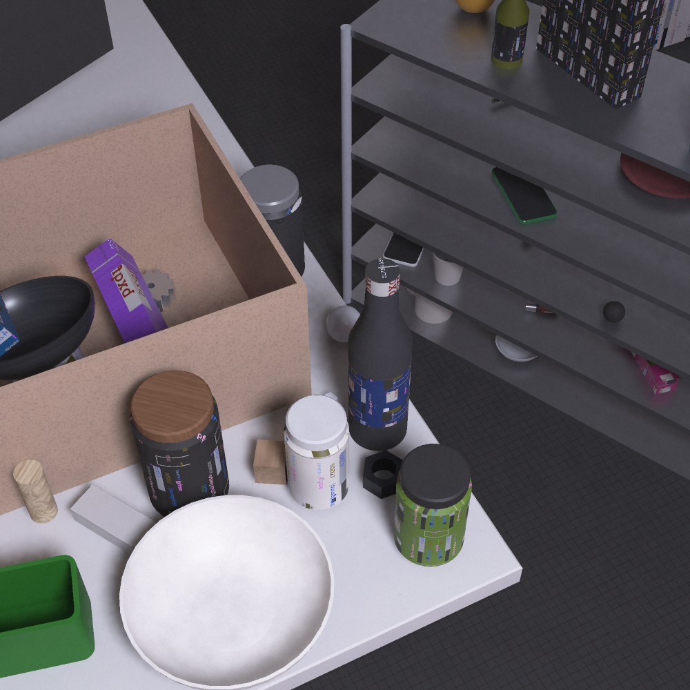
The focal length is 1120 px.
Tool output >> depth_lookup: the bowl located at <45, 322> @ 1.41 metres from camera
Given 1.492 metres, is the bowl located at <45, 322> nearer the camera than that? yes
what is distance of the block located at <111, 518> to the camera The z-distance from the camera to the block located at <111, 518> is 1.315 metres.
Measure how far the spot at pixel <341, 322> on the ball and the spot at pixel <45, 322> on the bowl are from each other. Going straight from the spot at pixel <341, 322> on the ball to the spot at pixel <45, 322> on the bowl covers 0.38 metres.
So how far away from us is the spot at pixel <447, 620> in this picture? Relative to the camera, the spot at pixel <447, 620> sits at a depth of 2.501 metres.
